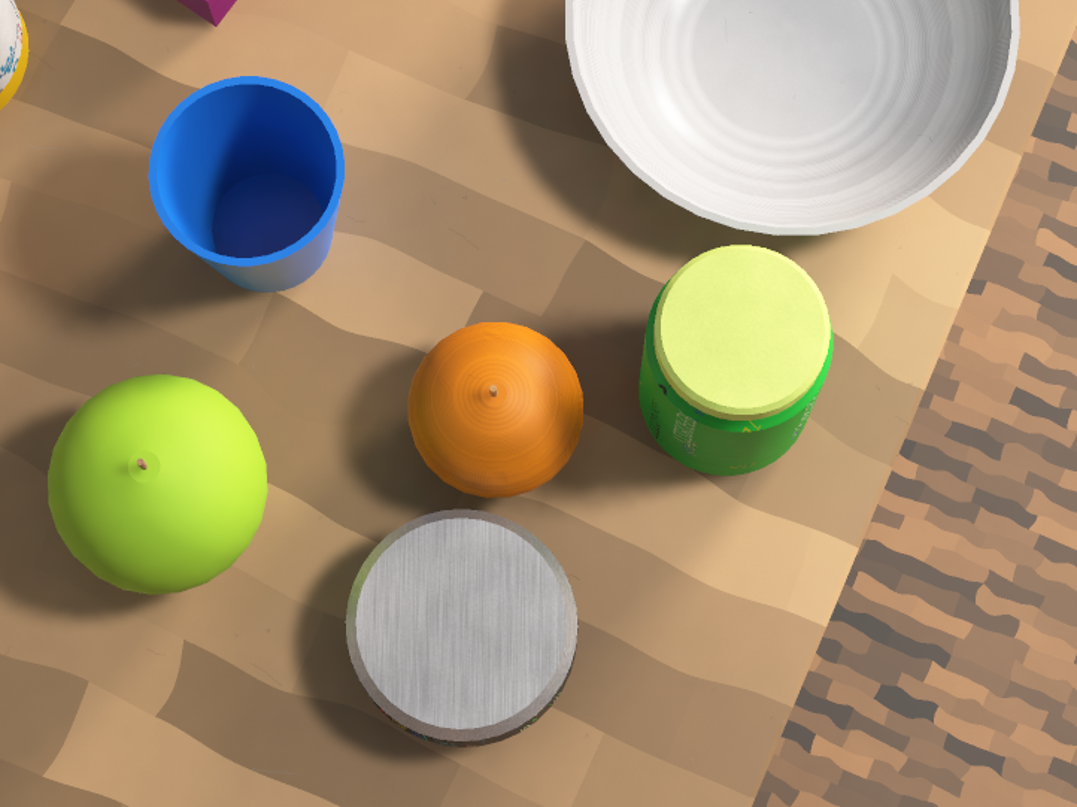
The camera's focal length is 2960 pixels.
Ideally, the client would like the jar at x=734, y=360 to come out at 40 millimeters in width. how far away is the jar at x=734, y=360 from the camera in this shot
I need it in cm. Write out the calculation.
Physical span ~ 6.4 cm
Edge pixels: (645, 342), (823, 378)
Apparent span = sqrt((823 - 645)**2 + (378 - 342)**2) = 182 px
Depth = focal length * physical span / apparent span = 2960 * 6.4 / 182 = 104.1 cm
